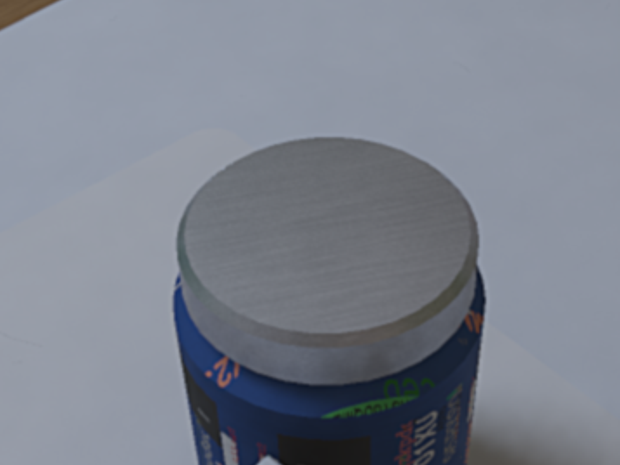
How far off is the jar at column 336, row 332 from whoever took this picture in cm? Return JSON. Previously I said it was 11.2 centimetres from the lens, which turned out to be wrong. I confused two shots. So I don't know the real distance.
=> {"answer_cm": 20.3}
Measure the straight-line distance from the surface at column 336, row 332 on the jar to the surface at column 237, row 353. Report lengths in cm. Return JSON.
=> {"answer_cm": 2.2}
